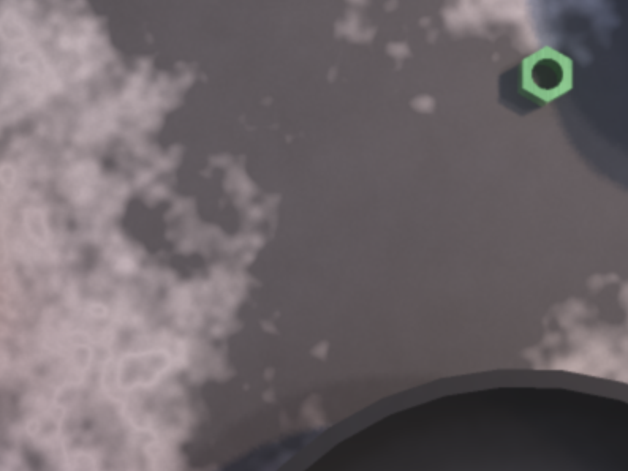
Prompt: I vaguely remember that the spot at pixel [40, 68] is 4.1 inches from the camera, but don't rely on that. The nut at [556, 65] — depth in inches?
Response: I'd estimate 6.2 inches.

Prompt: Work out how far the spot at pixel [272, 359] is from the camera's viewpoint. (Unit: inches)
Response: About 6.4 inches.

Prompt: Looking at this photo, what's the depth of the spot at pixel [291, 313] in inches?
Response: Around 6.4 inches.

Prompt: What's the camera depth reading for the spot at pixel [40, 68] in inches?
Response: Roughly 6.6 inches.

